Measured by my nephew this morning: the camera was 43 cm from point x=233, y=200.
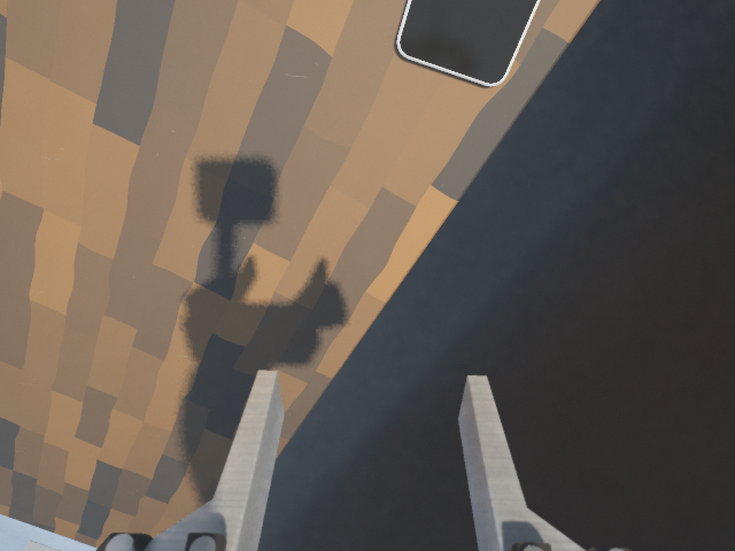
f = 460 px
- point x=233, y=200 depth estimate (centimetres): 43
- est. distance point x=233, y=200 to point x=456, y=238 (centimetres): 30
